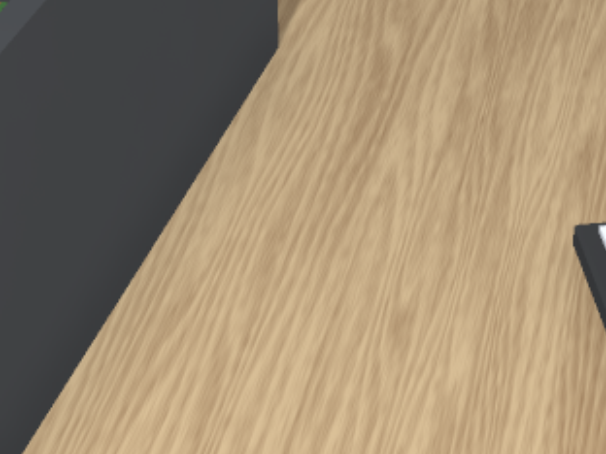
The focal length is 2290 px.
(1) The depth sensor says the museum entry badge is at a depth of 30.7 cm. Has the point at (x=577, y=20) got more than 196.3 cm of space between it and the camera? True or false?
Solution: false
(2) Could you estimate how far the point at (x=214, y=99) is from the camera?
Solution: approximately 111.9 cm
